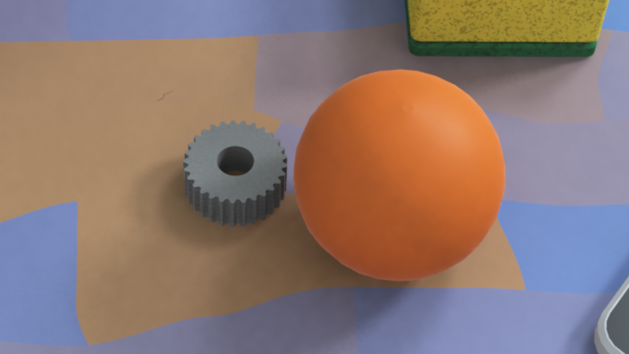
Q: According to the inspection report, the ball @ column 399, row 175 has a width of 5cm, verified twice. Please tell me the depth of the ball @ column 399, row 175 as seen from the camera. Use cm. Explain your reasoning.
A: True size = 5.0 cm, as given
Endpoints: (293, 175), (504, 175)
Size in pixels = 504 - 293 = 211 px
Focal length ≈ 1490 px
Distance from the camera = focal length * true size / size in pixels = 1490 * 5.0 / 211 = 35.3 cm
